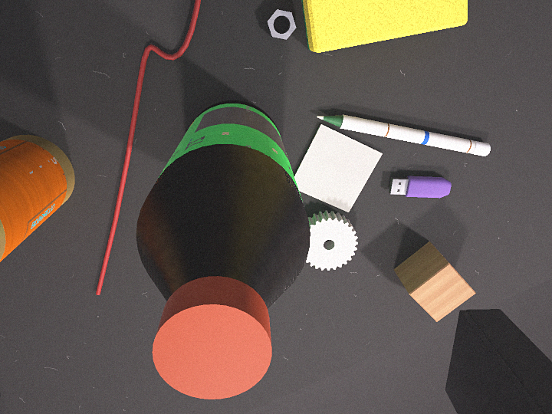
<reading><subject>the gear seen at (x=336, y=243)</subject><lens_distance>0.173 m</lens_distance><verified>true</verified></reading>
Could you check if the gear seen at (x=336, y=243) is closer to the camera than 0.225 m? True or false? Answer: true
